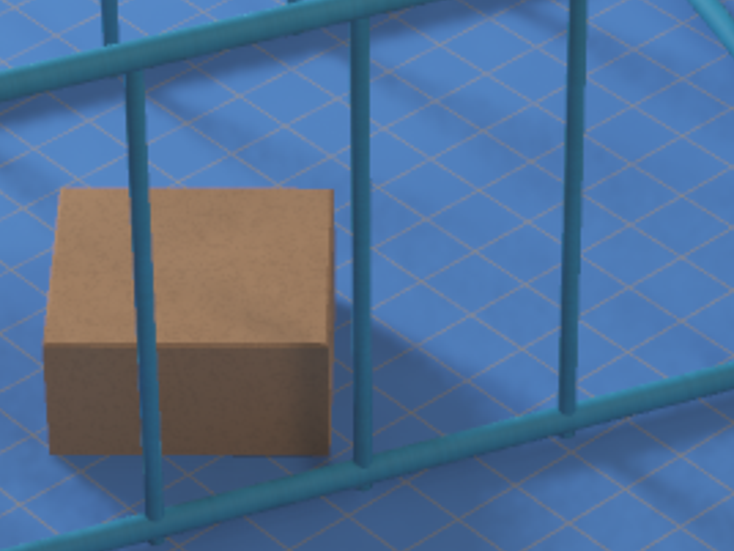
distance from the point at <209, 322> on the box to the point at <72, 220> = 5.1 cm.
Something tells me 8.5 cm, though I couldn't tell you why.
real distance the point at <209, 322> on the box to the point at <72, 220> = 5.1 cm.
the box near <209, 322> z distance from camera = 101.6 cm.
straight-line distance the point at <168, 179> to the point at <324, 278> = 9.8 cm.
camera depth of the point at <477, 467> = 102.6 cm.
